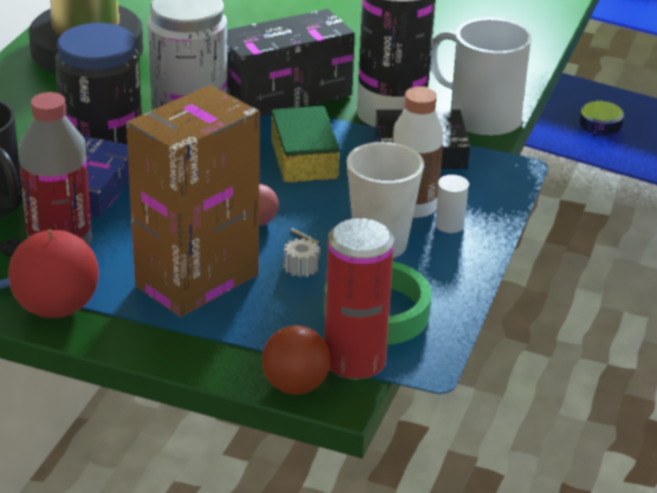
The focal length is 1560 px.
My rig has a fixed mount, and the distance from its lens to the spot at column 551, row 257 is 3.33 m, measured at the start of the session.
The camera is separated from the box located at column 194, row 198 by 1.58 m.
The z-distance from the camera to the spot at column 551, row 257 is 3.33 m.
